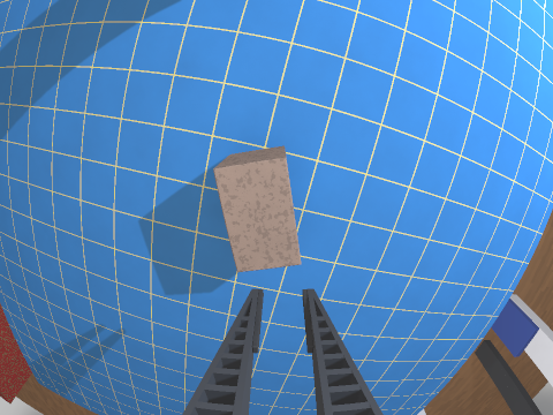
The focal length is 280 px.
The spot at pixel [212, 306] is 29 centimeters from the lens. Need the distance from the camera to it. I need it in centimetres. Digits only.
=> 29
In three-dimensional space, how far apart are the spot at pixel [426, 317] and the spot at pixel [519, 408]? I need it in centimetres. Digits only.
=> 169.1
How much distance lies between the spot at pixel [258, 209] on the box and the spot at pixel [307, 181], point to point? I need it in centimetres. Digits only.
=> 7.4
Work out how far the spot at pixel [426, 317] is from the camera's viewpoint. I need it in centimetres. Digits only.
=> 29.7
